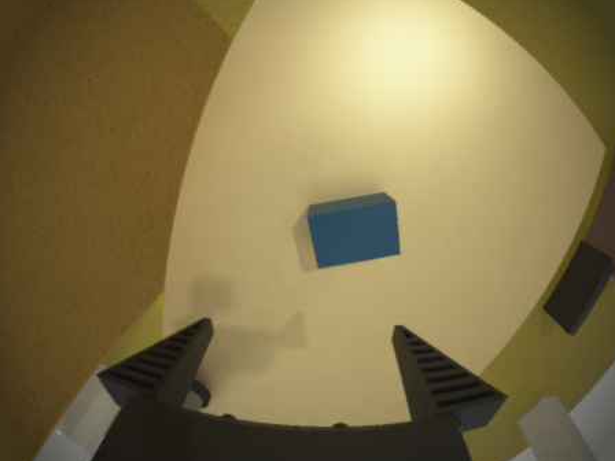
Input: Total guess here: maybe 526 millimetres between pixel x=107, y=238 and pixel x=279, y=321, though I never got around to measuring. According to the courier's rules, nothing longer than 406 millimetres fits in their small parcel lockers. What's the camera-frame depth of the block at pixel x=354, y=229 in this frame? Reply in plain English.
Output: The block at pixel x=354, y=229 is at a depth of 233 millimetres.
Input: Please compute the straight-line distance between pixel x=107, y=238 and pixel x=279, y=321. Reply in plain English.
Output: The 3D distance between pixel x=107, y=238 and pixel x=279, y=321 comes to 554 millimetres.
